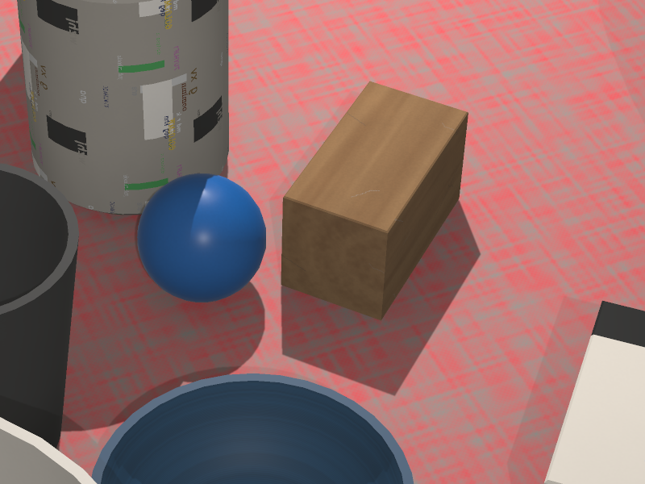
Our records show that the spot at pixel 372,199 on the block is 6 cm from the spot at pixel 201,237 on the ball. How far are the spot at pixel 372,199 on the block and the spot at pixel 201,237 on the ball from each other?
It comes to 6 cm.
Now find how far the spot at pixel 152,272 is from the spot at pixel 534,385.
It comes to 14 cm.
